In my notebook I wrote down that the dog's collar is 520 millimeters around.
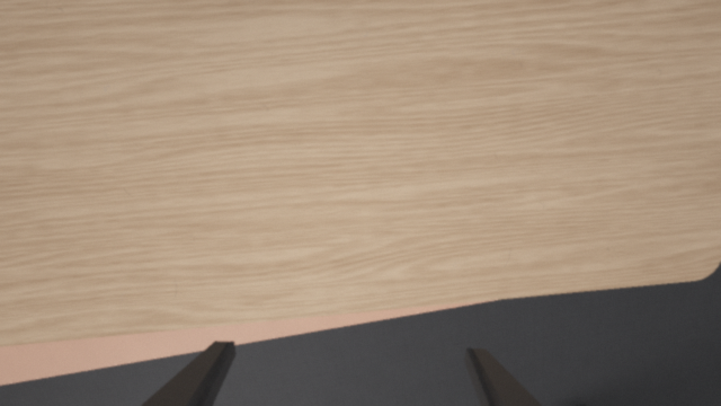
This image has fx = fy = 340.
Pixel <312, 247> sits 217 millimeters from the camera.
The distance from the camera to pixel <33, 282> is 218 millimeters.
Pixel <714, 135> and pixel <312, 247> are 251 millimeters apart.
